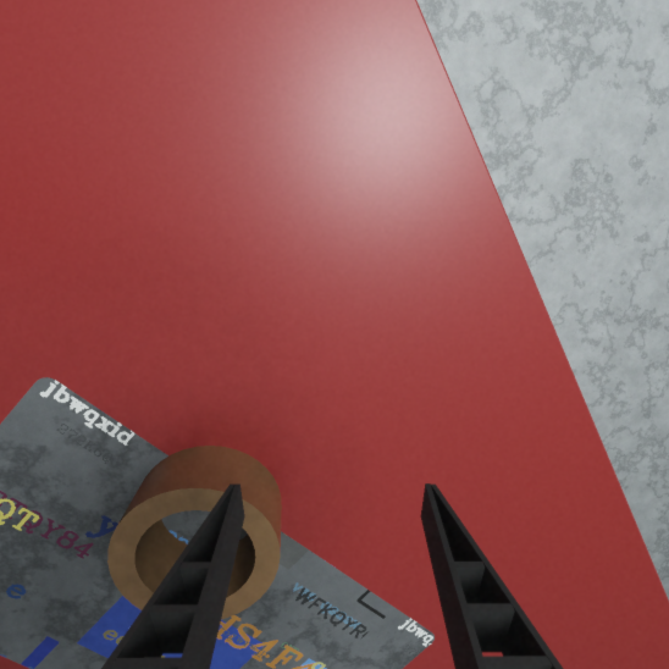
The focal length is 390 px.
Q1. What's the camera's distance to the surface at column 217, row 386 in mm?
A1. 273 millimeters

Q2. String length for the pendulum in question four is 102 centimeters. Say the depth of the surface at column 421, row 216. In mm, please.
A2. 257 millimeters

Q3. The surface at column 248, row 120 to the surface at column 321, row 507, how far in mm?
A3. 281 millimeters

